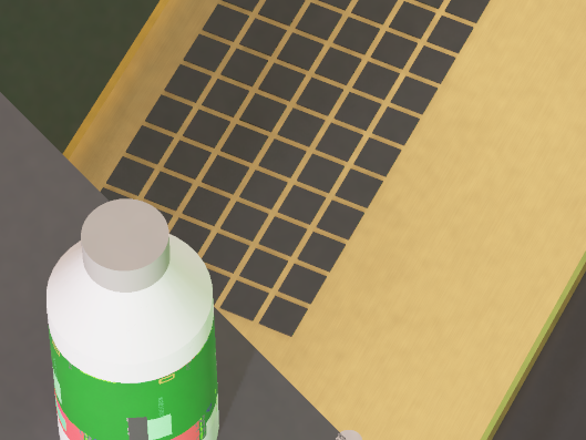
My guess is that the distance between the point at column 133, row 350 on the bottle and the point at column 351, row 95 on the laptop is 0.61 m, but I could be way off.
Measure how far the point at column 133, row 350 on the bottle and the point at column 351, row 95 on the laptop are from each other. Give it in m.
approximately 0.57 m
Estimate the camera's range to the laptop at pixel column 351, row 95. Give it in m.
approximately 2.29 m
